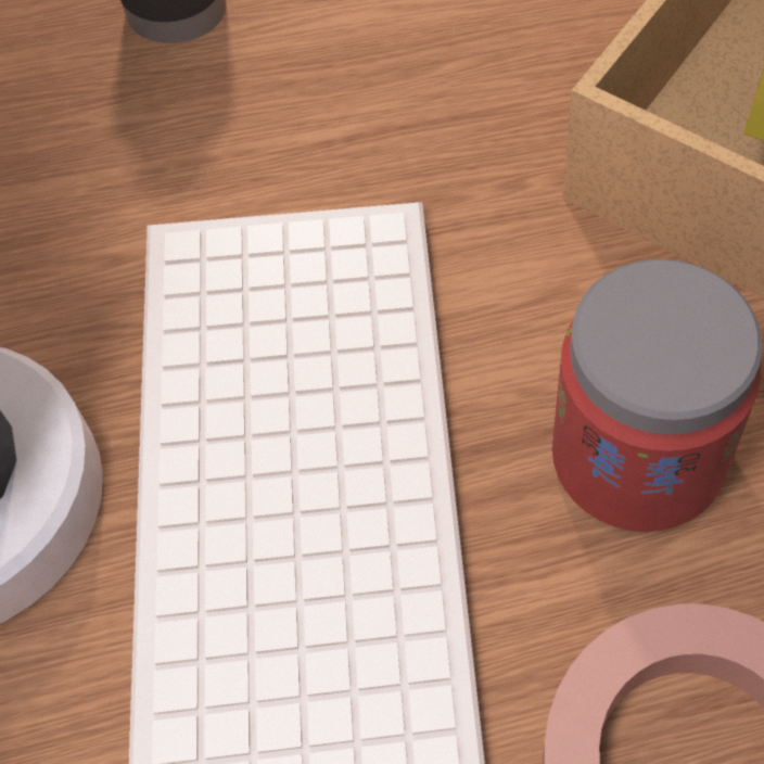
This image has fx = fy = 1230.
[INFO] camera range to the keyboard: 50.6 cm
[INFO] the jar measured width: 7.3 cm
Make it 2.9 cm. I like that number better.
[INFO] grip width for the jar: 7.3 cm
